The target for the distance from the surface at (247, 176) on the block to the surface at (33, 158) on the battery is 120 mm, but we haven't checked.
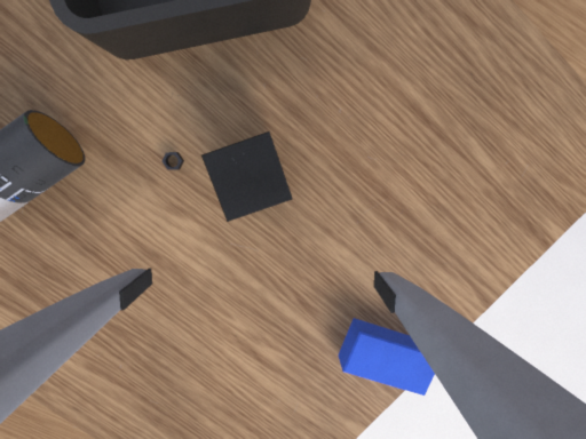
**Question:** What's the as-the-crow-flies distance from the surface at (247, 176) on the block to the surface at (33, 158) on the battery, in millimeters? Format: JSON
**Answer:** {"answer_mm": 100}

